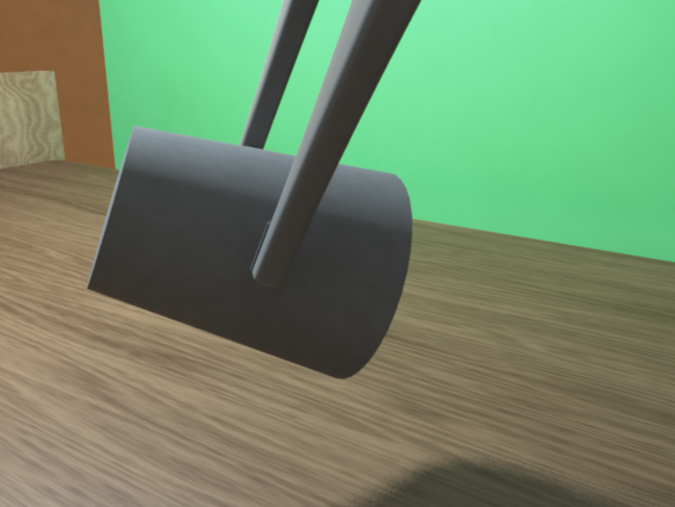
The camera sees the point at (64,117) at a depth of 2.31 meters.
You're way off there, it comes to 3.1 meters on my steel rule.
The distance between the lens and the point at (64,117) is 3.1 meters.
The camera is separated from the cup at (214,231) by 0.26 meters.
